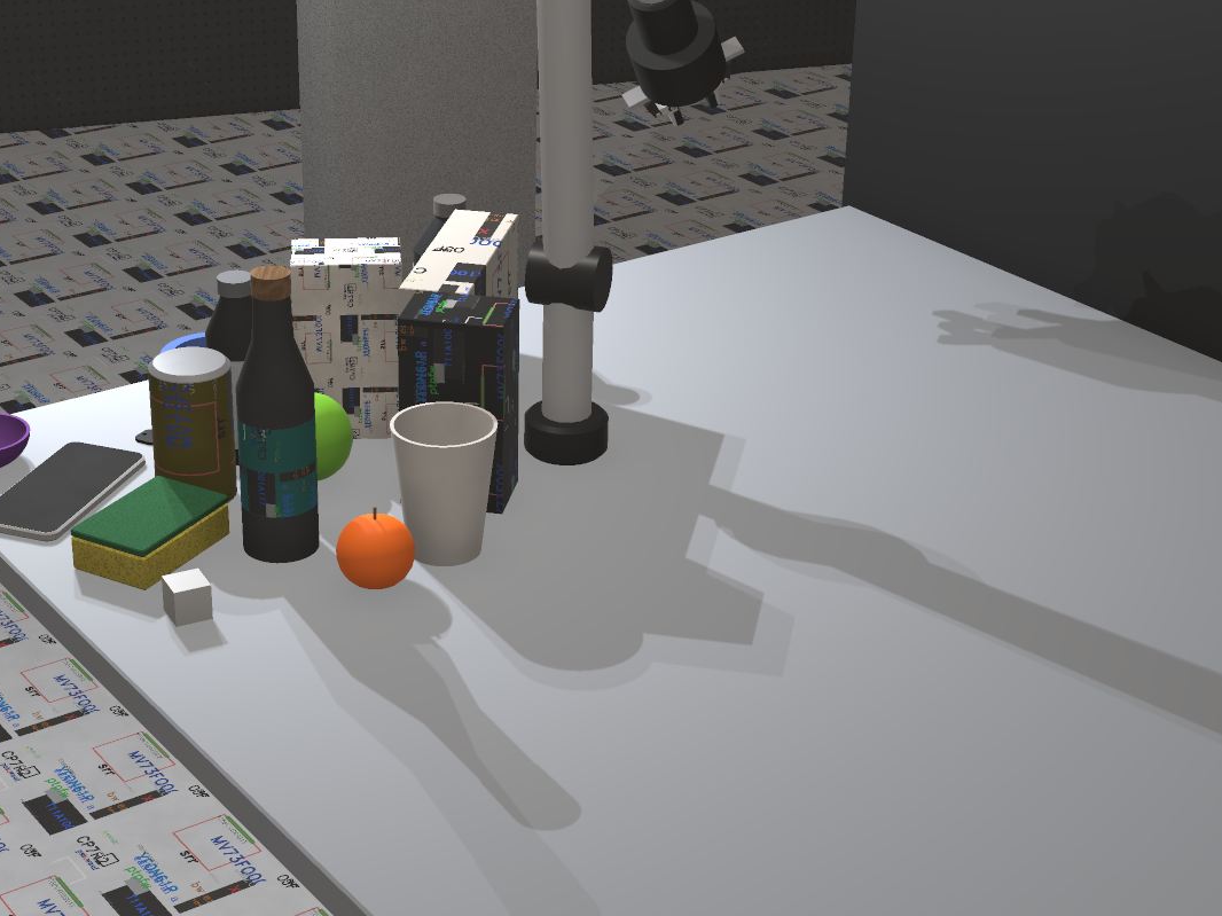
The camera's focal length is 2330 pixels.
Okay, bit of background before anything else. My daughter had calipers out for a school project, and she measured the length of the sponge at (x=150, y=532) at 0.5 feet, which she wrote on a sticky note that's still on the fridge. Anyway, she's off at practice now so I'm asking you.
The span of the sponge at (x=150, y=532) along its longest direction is 0.5 feet.
